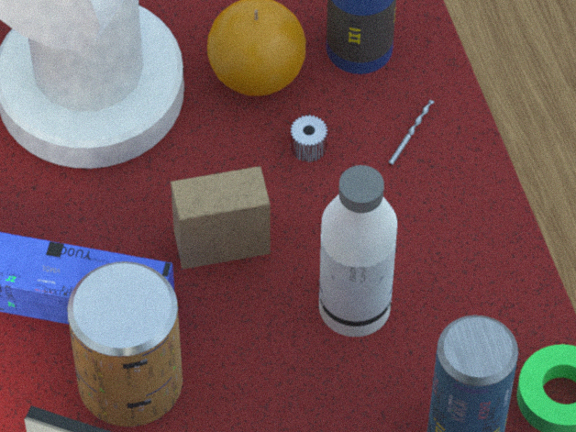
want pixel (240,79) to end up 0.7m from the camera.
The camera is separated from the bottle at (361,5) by 1.8m.
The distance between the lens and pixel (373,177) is 1.6m.
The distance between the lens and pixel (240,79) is 1.8m.
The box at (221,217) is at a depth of 1.7m.
